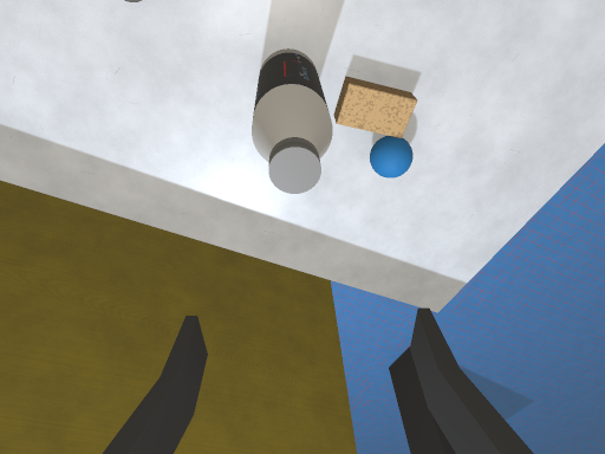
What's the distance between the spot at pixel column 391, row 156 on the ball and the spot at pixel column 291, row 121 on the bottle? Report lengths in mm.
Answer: 164
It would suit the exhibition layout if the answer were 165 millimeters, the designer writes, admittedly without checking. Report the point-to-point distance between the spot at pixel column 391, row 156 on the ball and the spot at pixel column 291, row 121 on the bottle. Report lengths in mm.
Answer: 164
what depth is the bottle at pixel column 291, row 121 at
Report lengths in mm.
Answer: 229
